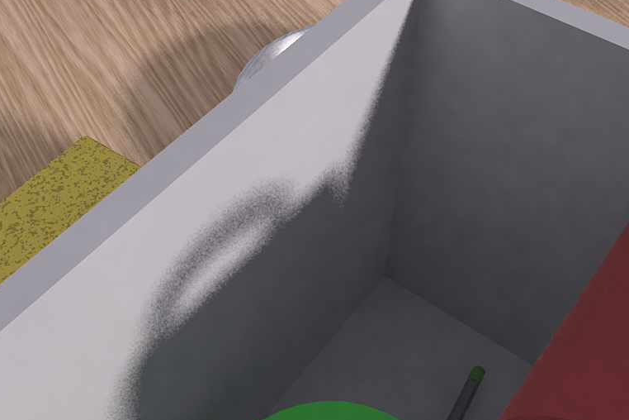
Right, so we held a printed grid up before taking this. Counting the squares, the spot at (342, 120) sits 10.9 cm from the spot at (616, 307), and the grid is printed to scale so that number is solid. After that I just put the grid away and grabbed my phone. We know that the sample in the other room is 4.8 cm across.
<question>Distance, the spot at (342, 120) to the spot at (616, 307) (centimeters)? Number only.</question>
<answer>10.9</answer>
